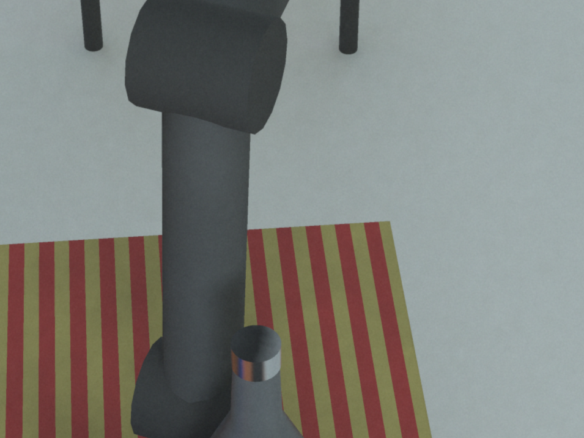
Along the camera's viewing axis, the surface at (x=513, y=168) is 2.598 m out.
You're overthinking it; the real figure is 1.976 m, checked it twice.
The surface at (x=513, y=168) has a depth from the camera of 1.976 m.
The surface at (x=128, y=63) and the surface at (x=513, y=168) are 1.203 m apart.
